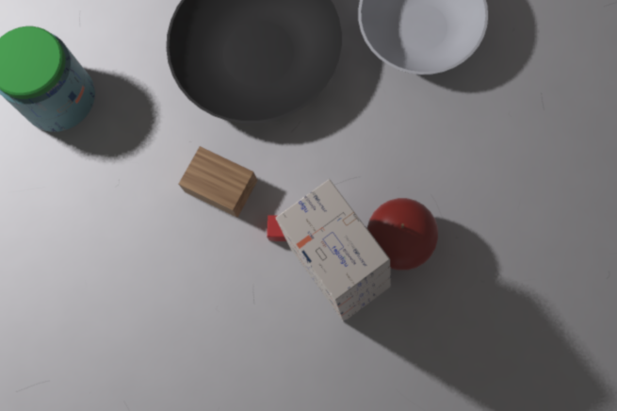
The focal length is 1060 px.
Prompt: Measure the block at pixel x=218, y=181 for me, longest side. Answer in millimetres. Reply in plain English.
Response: It's about 70 millimeters long.

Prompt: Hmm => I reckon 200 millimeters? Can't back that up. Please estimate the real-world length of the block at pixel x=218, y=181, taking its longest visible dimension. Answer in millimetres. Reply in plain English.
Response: Probably 70 millimeters.

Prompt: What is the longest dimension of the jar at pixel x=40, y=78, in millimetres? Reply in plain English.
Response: Approximately 127 millimeters.

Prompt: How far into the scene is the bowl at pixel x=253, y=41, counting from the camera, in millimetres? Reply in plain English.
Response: That's 1203 millimeters.

